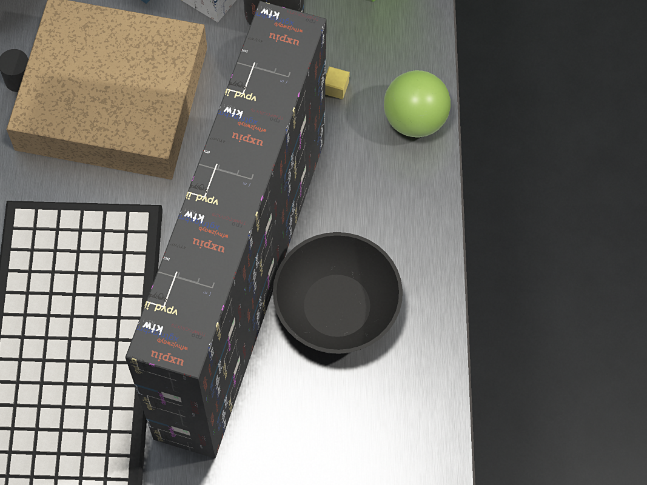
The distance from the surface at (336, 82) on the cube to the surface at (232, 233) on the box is 299 millimeters.
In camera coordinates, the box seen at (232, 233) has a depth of 1065 millimeters.
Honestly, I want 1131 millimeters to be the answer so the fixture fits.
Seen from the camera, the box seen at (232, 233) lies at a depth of 1065 millimeters.
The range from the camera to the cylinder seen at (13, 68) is 1314 millimeters.
